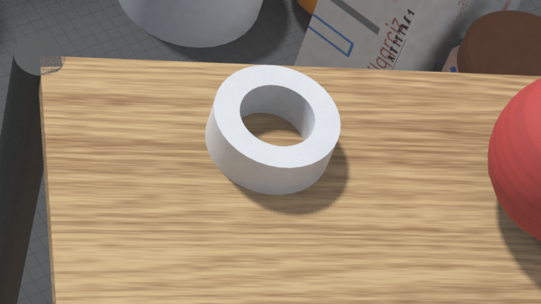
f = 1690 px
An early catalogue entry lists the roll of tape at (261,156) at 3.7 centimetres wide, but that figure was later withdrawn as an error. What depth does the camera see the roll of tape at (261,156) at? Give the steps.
Physical size ~ 5.2 cm
Edge pixels: (211, 109), (333, 150)
Size in the image = sqrt((333 - 211)**2 + (150 - 109)**2) = 129 px
Distance = focal length * physical size / size in the image = 1690 * 5.2 / 129 = 68.1 cm
